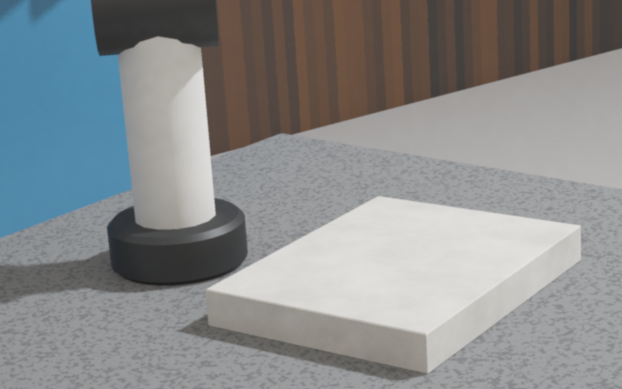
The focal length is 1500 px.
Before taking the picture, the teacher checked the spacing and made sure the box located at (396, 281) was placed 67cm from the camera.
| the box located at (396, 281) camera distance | 67cm. |
